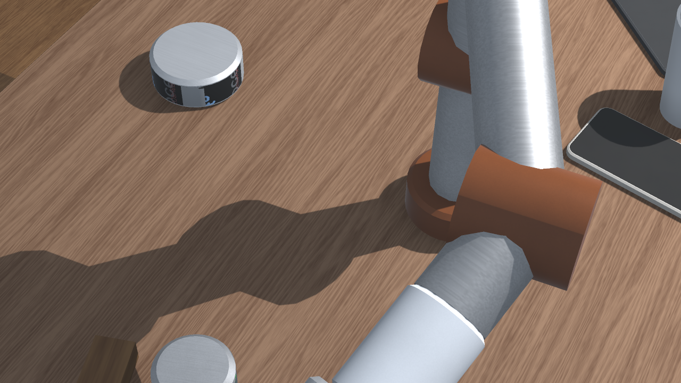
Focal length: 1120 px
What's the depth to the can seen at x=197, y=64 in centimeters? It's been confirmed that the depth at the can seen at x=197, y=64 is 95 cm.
95 cm

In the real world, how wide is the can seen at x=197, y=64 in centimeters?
8 cm

